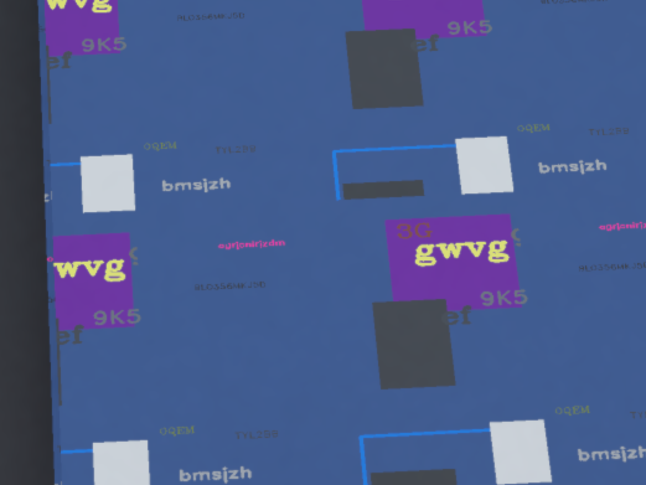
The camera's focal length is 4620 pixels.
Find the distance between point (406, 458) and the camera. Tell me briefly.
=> 64.2 cm, roughly.
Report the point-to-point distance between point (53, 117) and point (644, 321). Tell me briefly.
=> Just about 9.5 cm.
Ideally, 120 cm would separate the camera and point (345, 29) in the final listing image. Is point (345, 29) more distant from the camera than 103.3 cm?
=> no
